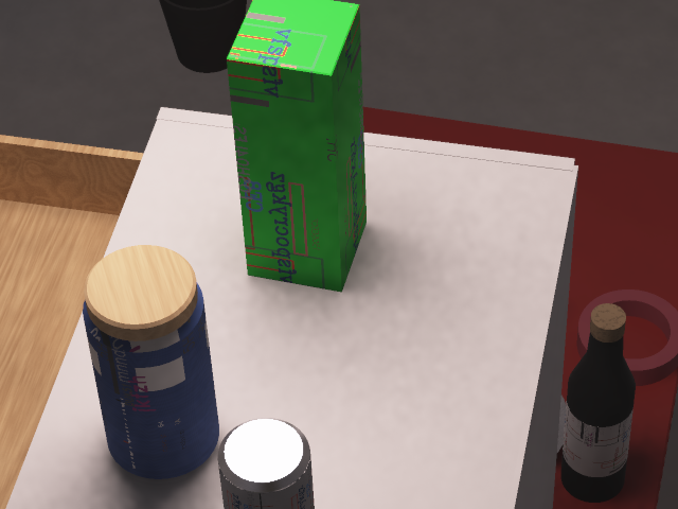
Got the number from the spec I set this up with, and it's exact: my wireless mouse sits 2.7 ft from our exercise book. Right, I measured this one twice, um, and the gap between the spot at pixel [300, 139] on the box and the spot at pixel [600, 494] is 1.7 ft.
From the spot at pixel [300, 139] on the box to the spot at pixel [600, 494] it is 1.7 ft.
